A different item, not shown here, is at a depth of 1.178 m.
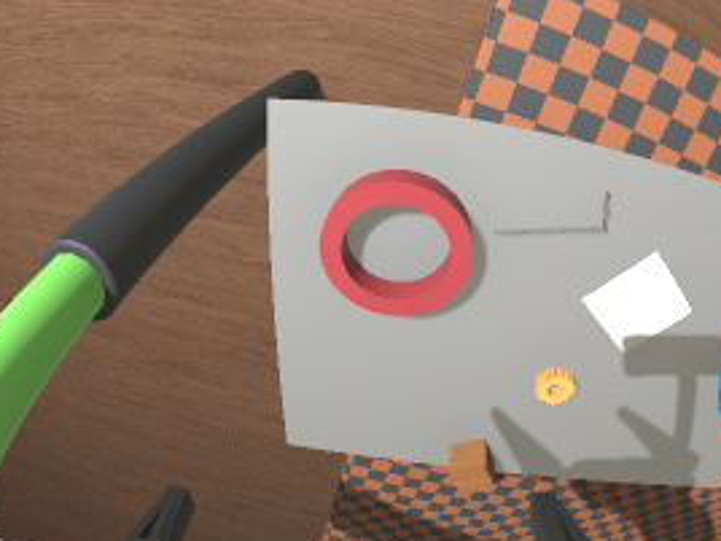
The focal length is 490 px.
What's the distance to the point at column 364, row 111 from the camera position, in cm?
31.2 centimetres
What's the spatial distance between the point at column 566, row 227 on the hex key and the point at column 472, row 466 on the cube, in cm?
25 centimetres
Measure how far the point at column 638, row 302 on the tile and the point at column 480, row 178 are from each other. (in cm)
16.4 centimetres
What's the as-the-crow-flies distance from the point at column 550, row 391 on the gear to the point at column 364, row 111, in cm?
28.4 centimetres
